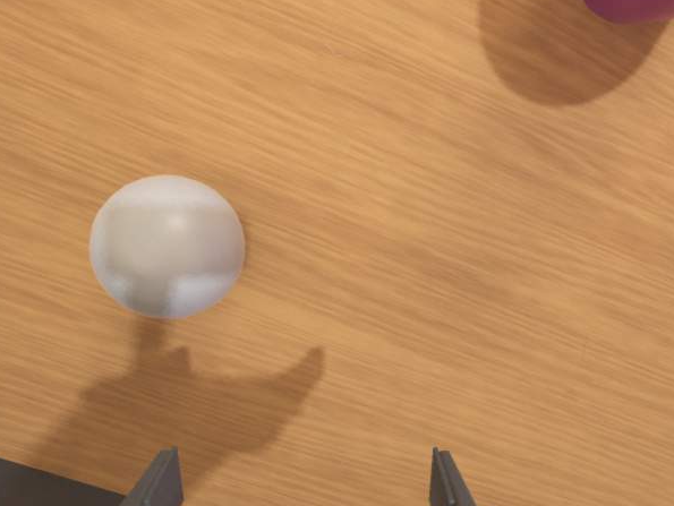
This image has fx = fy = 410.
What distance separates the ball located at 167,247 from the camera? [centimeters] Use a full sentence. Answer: The z-distance from the camera to the ball located at 167,247 is 13.9 cm.
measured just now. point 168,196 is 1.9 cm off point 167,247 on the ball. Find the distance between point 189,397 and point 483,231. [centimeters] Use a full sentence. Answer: As the crow flies, point 189,397 to point 483,231 is 17.5 cm.
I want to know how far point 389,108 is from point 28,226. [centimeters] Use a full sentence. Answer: The segment joining point 389,108 and point 28,226 has a length of 17.5 cm.
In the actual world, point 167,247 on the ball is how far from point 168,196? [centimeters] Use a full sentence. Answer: Measured point to point, point 167,247 on the ball and point 168,196 are 1.9 cm apart.
